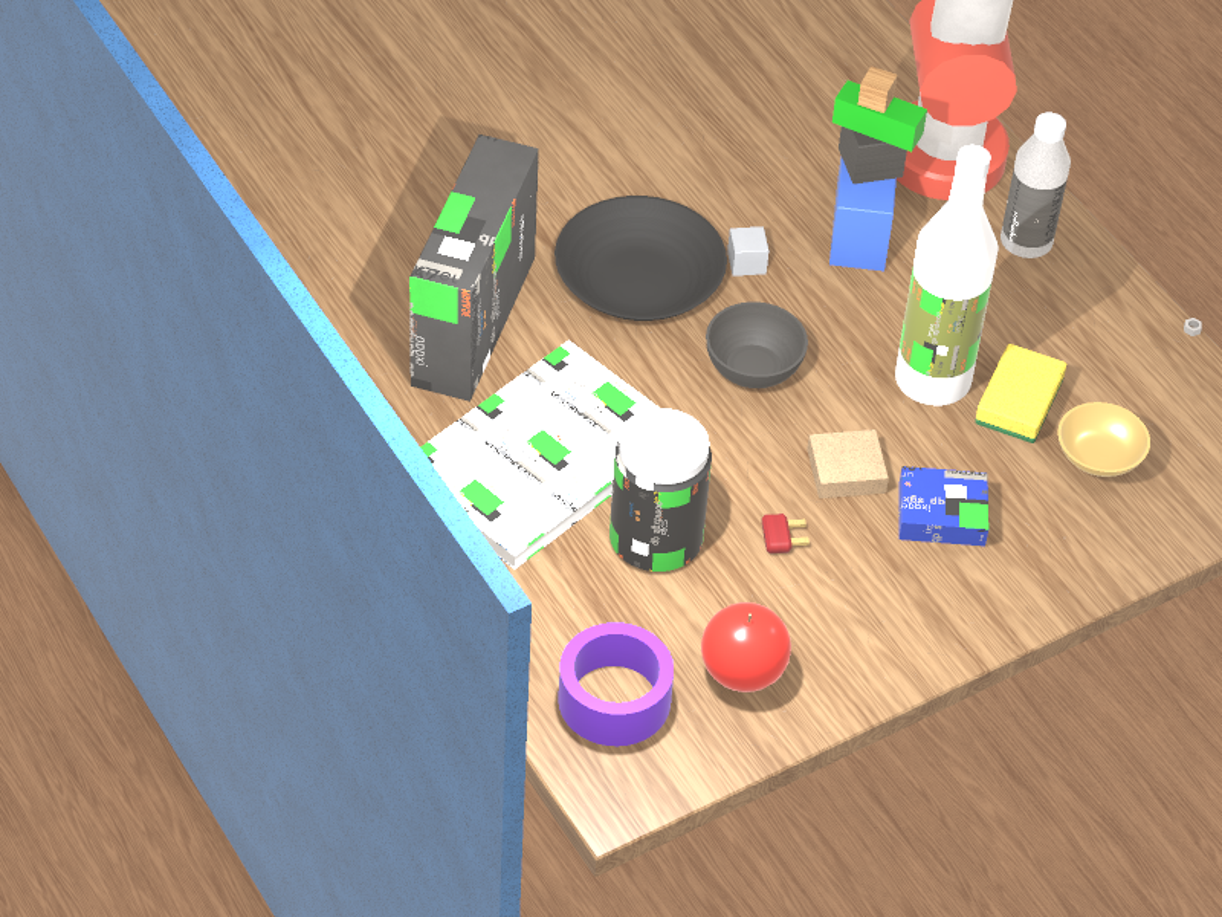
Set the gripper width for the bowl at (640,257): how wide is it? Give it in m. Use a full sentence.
The span of the bowl at (640,257) from edge to edge is 0.17 metres.
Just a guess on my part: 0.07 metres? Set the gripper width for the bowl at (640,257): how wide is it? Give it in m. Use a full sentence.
The physical width of the bowl at (640,257) comes out to 0.17 metres.
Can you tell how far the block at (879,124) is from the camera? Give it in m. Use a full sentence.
The z-distance from the camera to the block at (879,124) is 3.02 metres.
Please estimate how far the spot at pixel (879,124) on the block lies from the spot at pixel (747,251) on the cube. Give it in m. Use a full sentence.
From the spot at pixel (879,124) on the block to the spot at pixel (747,251) on the cube it is 0.18 metres.
